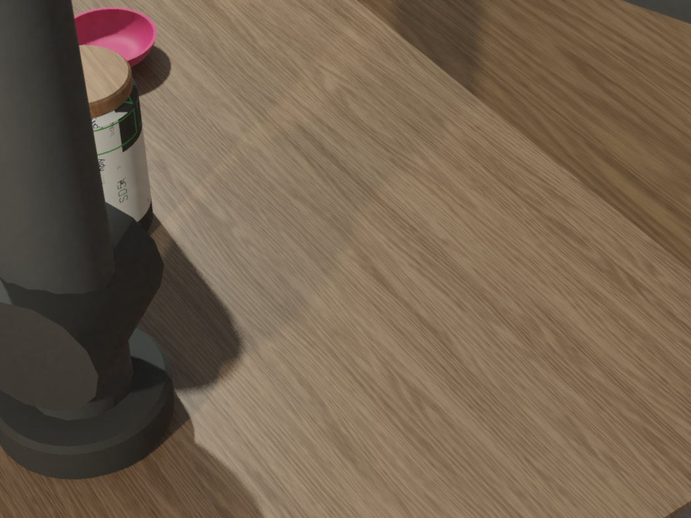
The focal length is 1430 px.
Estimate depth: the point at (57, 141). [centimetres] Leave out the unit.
82.2

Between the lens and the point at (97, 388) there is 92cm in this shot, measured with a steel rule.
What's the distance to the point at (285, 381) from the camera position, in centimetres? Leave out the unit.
105.4

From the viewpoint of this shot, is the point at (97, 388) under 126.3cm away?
Yep.

